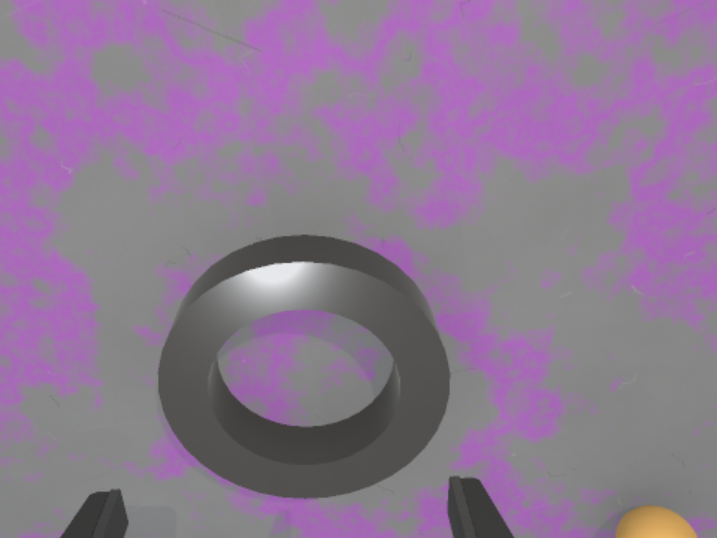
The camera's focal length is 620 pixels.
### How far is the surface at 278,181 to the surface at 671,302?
A straight line from the surface at 278,181 to the surface at 671,302 would be 16.8 centimetres long.

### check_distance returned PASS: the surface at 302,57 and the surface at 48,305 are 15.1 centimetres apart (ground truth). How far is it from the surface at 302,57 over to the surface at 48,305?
The surface at 302,57 and the surface at 48,305 are 15.1 centimetres apart.

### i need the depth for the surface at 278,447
The surface at 278,447 is at a depth of 28.1 centimetres.

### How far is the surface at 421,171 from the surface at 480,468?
Straight-line distance, the surface at 421,171 to the surface at 480,468: 16 centimetres.

